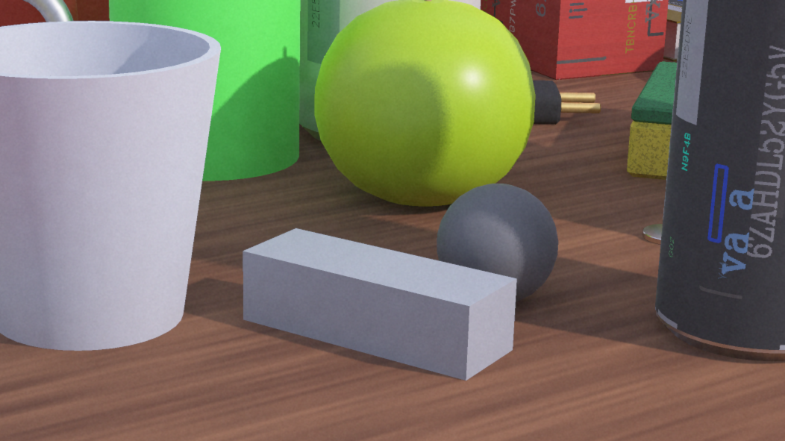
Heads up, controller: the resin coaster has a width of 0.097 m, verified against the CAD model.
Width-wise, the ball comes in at 0.034 m.
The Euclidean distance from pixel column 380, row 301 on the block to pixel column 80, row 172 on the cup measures 0.086 m.
